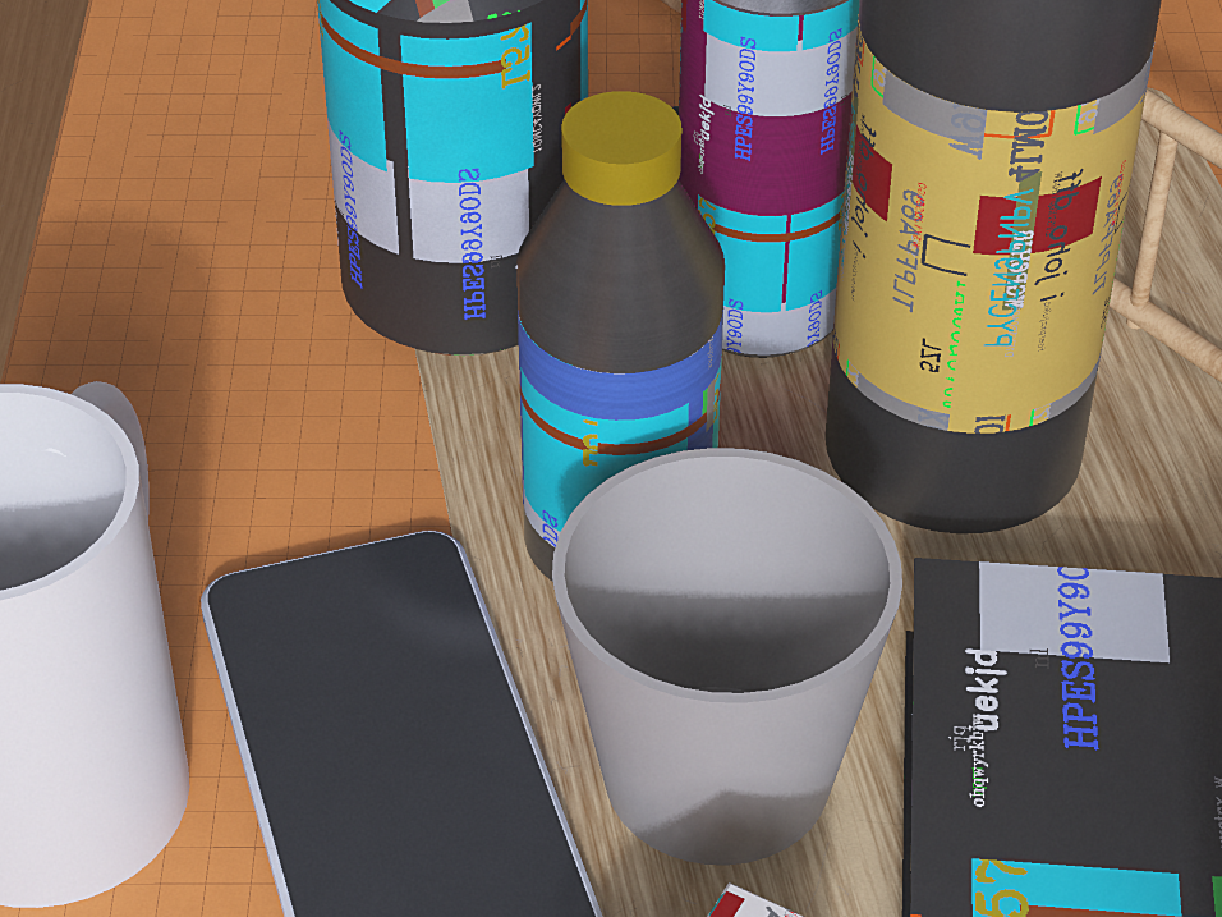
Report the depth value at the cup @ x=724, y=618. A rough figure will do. 71 cm.
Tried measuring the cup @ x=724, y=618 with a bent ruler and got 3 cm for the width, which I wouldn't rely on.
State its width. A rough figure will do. 8 cm.
